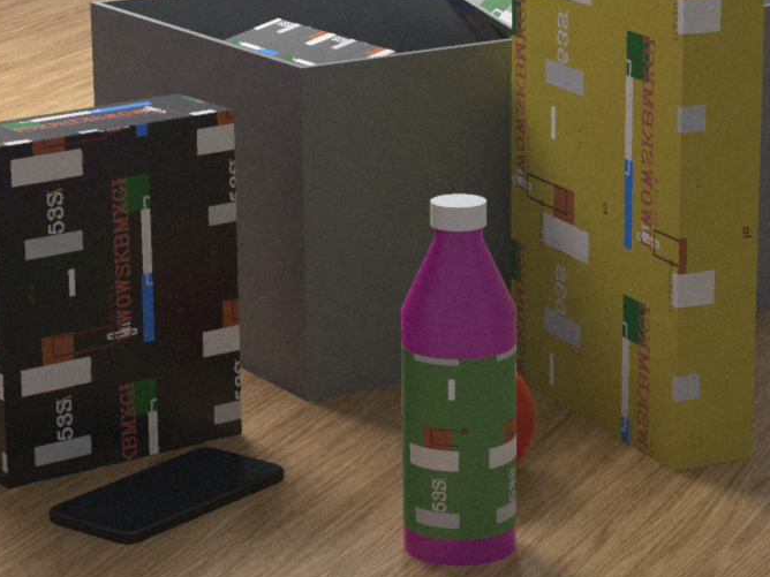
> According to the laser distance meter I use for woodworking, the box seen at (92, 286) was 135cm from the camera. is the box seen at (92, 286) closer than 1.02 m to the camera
No.
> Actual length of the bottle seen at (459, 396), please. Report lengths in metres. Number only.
0.17
